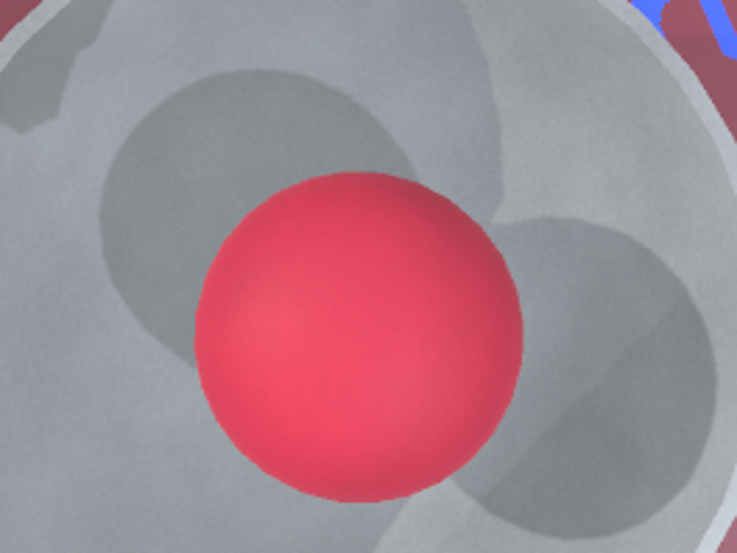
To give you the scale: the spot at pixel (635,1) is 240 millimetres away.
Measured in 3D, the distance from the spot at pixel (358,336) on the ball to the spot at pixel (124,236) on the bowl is 56 millimetres.
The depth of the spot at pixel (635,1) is 240 millimetres.
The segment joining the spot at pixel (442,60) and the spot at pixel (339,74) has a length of 16 millimetres.
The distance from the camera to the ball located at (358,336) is 194 millimetres.
